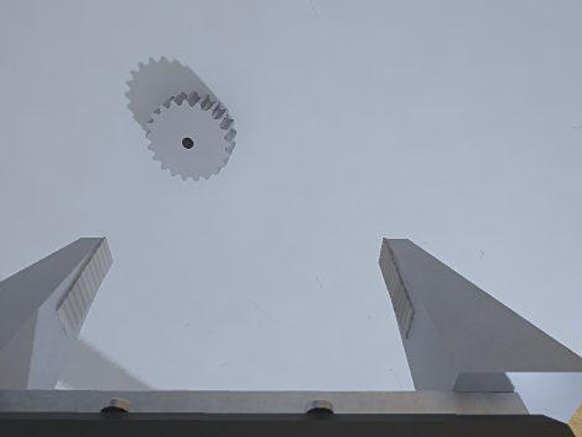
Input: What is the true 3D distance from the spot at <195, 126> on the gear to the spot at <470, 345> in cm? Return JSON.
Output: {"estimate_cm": 15.2}
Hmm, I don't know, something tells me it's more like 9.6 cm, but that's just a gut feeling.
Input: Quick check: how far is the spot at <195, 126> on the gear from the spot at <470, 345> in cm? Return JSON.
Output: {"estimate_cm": 15.2}
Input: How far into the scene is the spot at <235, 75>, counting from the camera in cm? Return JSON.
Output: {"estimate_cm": 18.2}
